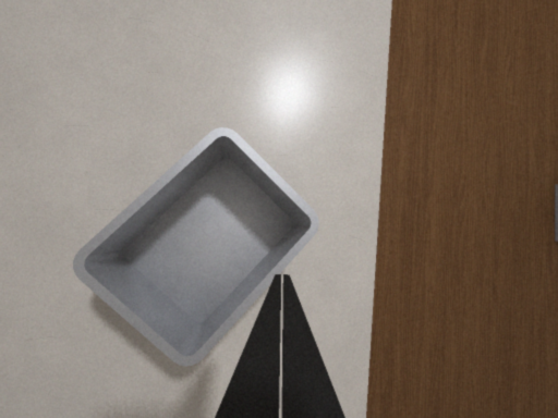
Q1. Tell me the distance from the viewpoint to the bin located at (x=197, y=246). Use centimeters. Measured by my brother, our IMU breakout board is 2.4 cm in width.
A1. roughly 23.6 cm

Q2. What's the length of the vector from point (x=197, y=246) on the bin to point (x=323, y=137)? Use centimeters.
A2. roughly 17.1 cm

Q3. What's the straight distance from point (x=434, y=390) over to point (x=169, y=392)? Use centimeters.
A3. roughly 117.2 cm

